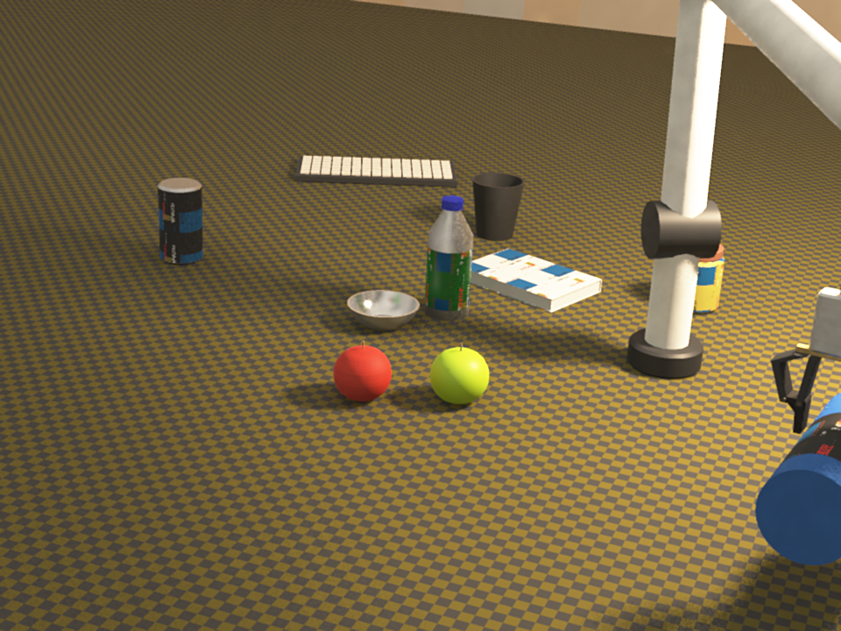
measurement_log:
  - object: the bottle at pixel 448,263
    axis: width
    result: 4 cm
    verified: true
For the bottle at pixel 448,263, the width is 4 cm.
